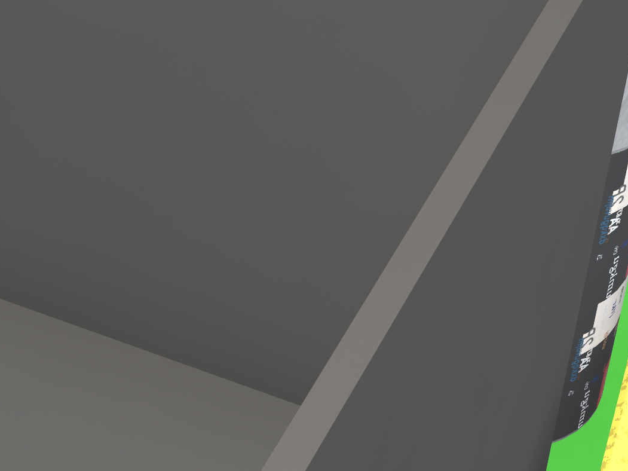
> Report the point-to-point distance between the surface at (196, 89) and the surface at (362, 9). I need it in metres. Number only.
0.063
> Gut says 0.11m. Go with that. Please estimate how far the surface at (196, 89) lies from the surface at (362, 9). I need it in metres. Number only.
0.063
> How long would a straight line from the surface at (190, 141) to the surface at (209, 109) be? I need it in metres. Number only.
0.015
